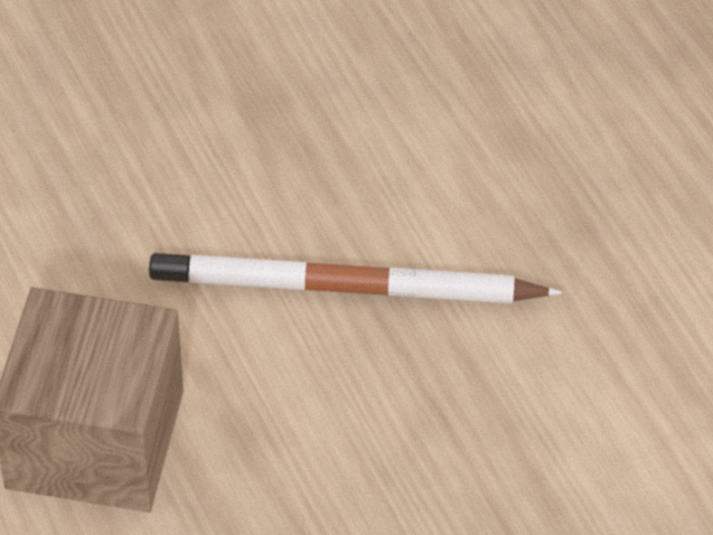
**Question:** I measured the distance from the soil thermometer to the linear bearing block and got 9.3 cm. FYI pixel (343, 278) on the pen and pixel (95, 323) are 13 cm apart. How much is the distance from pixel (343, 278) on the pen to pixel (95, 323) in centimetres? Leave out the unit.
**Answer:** 13

